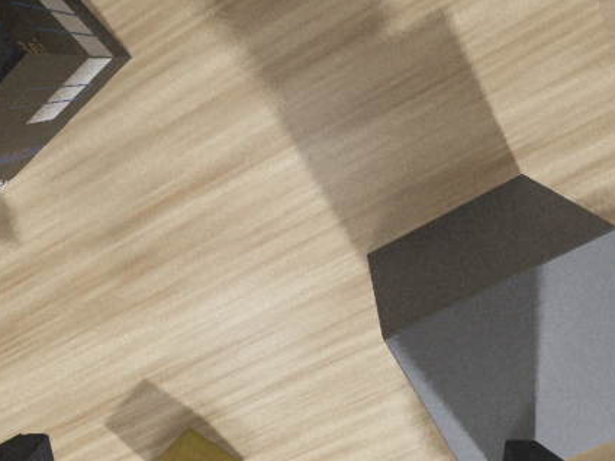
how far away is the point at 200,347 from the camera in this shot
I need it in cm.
12.4 centimeters
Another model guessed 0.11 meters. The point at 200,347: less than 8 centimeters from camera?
no
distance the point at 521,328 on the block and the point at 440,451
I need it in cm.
7.3 centimeters
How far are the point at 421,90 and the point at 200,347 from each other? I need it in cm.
8.1 centimeters
